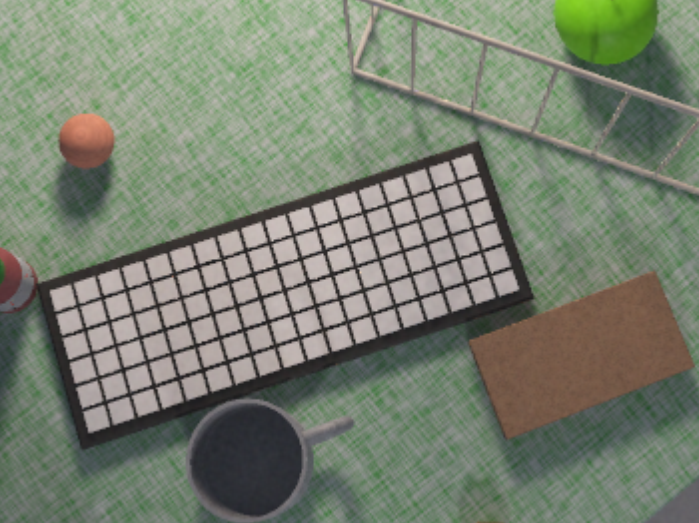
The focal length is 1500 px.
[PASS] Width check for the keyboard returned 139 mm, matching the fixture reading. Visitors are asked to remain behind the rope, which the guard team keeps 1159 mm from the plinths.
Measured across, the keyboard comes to 139 mm.
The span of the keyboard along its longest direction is 386 mm.
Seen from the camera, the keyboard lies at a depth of 1239 mm.
